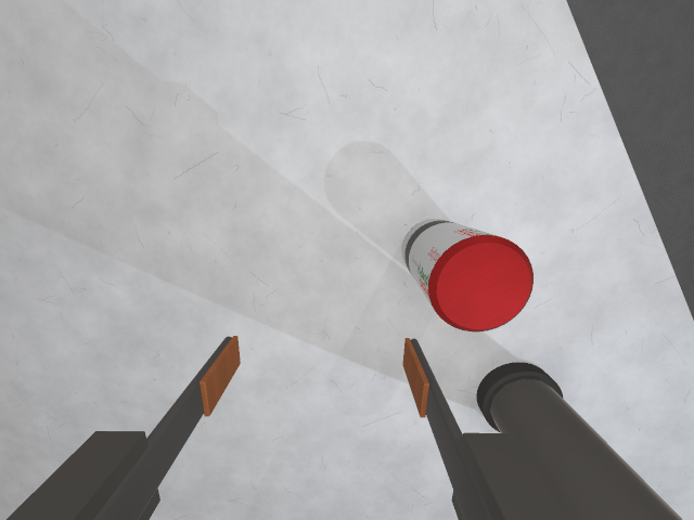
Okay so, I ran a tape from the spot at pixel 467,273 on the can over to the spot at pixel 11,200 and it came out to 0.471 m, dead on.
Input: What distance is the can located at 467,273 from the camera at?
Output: ~0.166 m
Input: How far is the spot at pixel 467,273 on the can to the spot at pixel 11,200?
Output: 0.471 m
